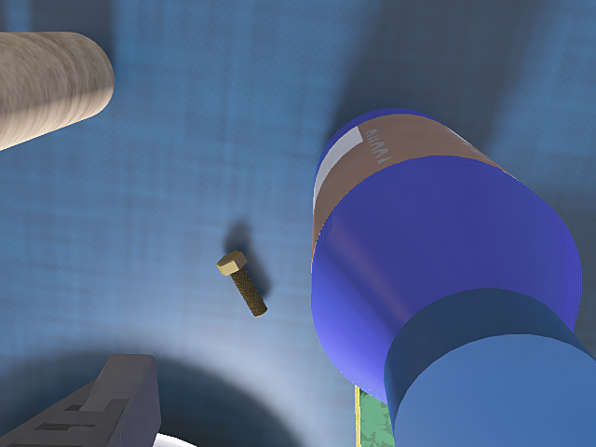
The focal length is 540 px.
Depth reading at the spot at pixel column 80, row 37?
17.2cm

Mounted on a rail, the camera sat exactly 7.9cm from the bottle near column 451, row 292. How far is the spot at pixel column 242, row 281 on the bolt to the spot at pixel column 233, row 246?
1.3cm

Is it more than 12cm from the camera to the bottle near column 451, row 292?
No

